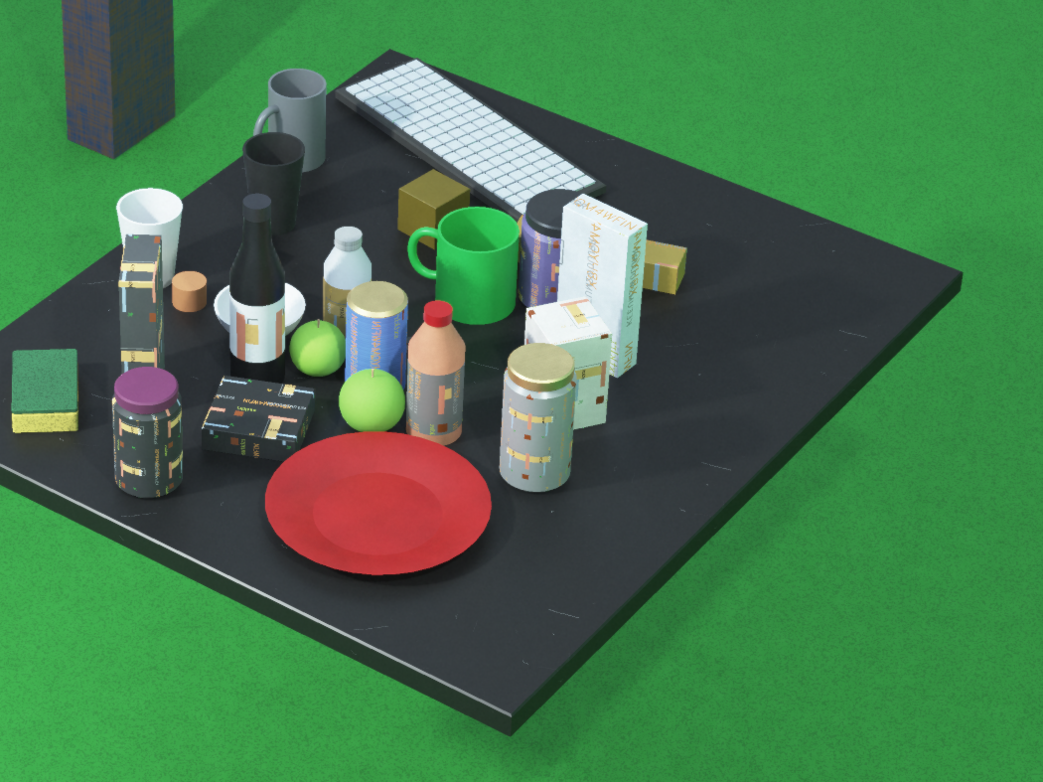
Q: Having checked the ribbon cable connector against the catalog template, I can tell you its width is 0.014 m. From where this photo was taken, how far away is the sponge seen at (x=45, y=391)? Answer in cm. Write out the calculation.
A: Real size: about 7.1 cm
Edge pixels: (12, 391), (77, 391)
Size in pixels = 77 - 12 = 65 px
Focal length: about 3390 px
Depth = focal length * real size / size in pixels = 3390 * 7.1 / 65 = 370.3 cm
